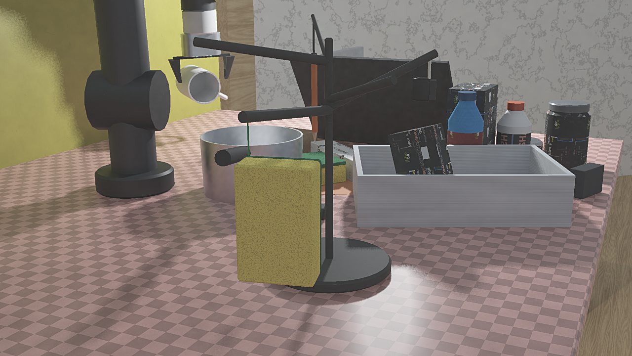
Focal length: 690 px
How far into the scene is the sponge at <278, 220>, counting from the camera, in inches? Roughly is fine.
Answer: ~25 in
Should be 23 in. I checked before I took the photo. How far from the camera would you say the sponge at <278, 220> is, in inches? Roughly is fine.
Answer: 23 in
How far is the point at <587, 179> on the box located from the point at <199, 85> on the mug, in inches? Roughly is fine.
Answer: ~32 in
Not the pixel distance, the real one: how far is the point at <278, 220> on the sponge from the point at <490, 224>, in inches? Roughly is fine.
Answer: ~16 in
